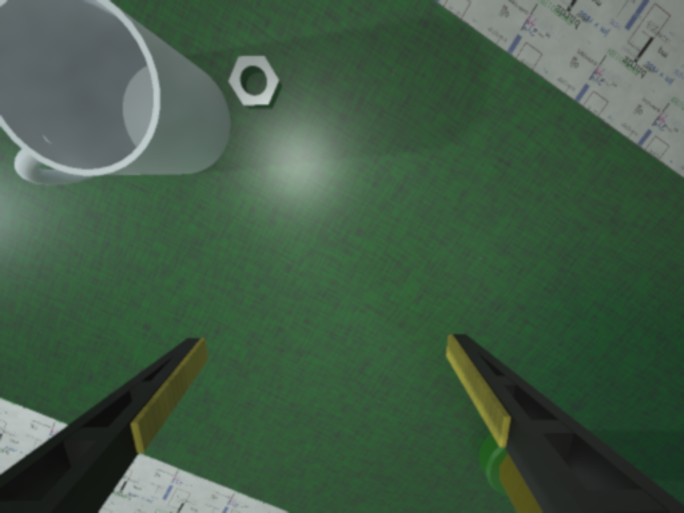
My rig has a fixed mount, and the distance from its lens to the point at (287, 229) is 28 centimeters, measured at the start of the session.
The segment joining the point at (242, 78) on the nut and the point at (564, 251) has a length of 32 centimeters.
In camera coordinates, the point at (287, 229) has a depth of 28 centimeters.
